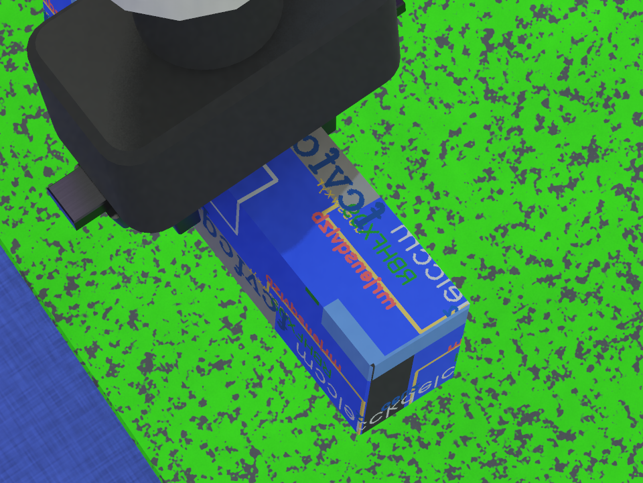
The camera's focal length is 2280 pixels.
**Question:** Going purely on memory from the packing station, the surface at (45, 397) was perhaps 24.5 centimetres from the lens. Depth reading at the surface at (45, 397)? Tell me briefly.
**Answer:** Looks like 181.5 centimetres.

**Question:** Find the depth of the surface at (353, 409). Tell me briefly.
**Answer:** Roughly 74.5 centimetres.

